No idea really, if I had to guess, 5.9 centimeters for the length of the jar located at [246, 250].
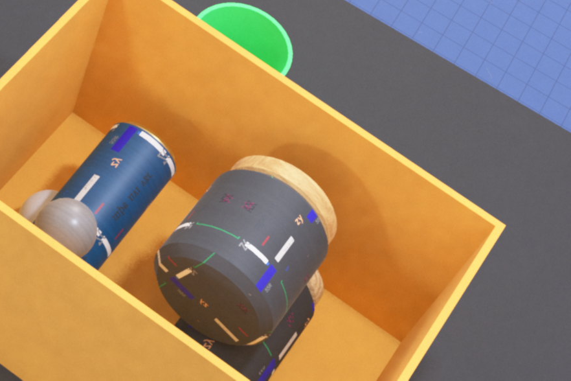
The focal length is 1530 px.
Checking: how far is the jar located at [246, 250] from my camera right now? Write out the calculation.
Physical span ~ 12.0 cm
Edge pixels: (189, 325), (304, 172)
Span in the image = sqrt((304 - 189)**2 + (325 - 172)**2) = 191 px
Distance from the camera = focal length * physical span / span in the image = 1530 * 12.0 / 191 = 96.1 cm
